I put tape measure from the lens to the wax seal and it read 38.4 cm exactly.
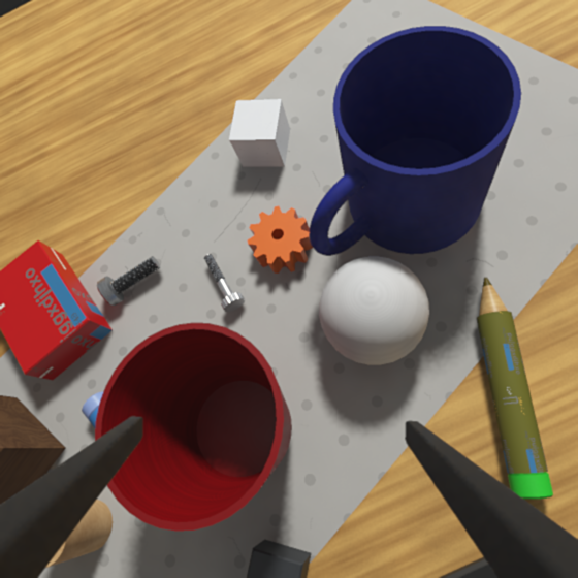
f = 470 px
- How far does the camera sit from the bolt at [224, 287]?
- Close to 28.8 cm.
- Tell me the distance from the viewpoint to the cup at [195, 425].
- 26.9 cm, roughly.
